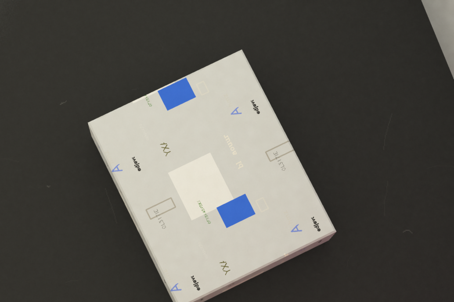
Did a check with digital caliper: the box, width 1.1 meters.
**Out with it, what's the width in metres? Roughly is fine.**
1.1 meters can't be right. It looks like about 0.07 meters.

